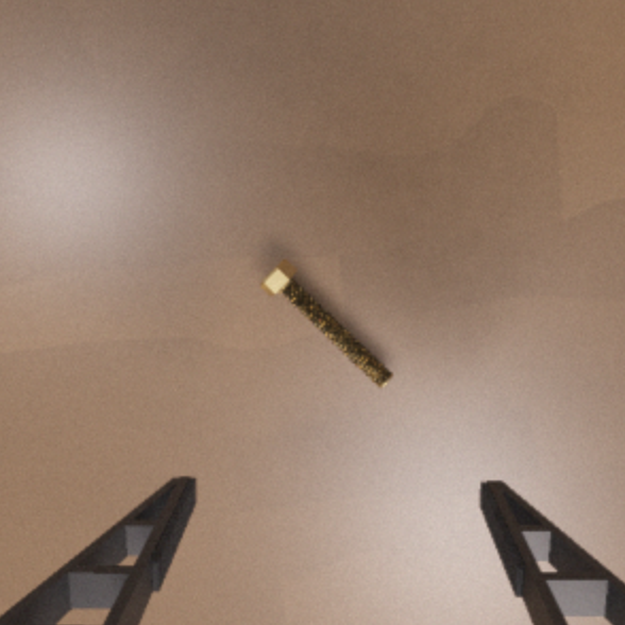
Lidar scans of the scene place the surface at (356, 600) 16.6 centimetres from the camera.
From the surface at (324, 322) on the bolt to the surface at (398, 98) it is 5 centimetres.
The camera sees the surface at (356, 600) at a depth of 16.6 centimetres.
